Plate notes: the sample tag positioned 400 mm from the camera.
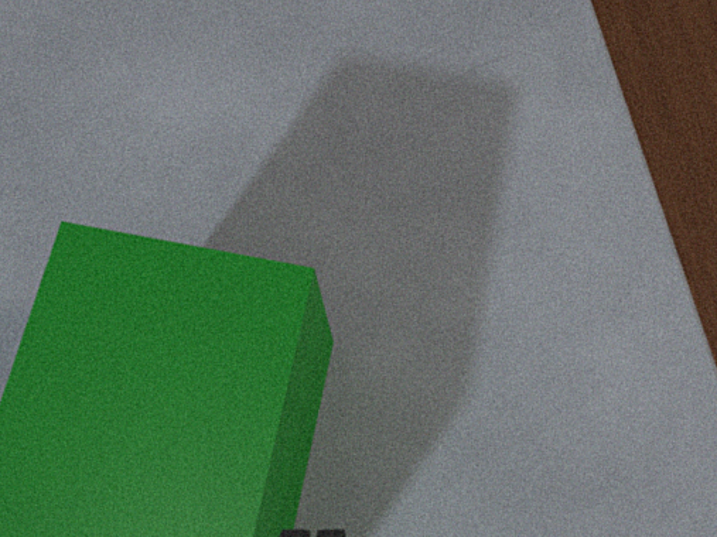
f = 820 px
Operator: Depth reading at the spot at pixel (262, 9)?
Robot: 261 mm
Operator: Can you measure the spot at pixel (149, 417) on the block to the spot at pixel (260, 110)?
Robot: 124 mm
